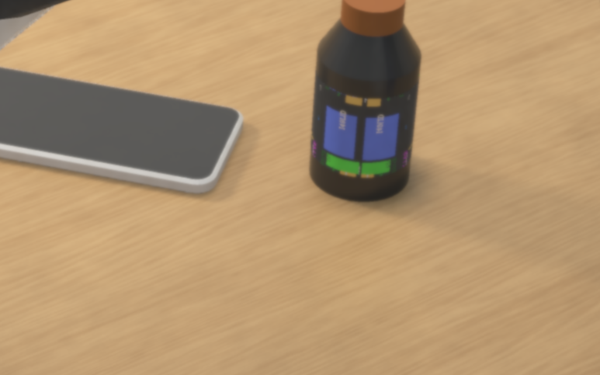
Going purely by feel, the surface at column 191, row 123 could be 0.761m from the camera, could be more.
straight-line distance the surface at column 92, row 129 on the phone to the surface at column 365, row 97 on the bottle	0.148m
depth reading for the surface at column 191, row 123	0.993m
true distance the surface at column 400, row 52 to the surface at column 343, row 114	0.041m
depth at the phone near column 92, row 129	0.984m
